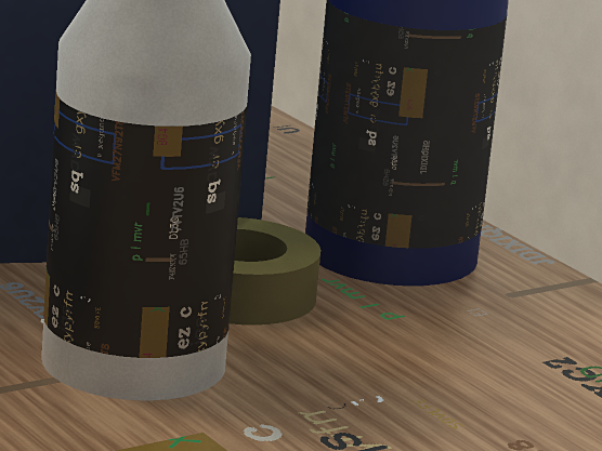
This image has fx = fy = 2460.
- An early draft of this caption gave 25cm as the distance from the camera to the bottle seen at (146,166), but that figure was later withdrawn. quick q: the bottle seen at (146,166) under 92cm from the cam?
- yes
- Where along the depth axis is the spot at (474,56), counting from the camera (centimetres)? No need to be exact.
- 88cm
